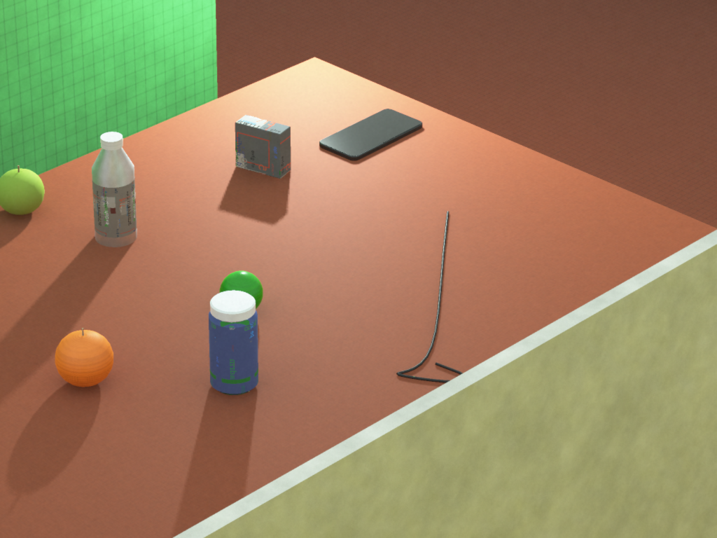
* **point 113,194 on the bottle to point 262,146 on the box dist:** 0.29 m
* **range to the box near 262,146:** 3.64 m
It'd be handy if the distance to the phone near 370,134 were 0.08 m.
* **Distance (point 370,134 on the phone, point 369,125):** 0.03 m
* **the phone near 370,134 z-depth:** 3.75 m
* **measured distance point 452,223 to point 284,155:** 0.28 m
